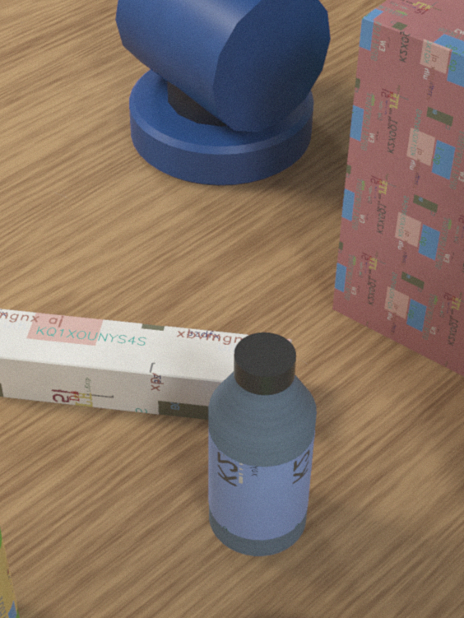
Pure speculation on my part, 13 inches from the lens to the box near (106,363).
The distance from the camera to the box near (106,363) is 27 inches.
